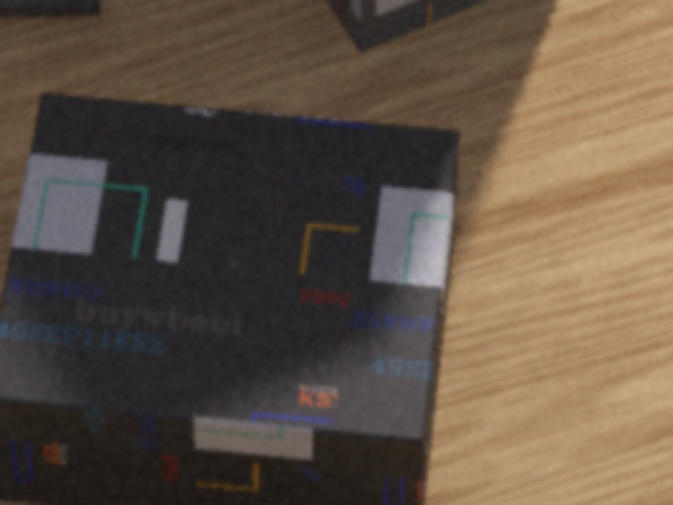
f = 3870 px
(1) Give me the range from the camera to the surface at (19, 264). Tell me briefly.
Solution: Looks like 895 millimetres.
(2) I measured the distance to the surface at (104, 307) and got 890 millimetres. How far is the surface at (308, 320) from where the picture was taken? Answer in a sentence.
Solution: It's 888 millimetres away.
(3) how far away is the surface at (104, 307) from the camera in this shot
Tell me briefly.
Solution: Using the given value, 890 millimetres.
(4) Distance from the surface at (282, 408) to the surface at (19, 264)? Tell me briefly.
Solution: Straight line: 73 millimetres.
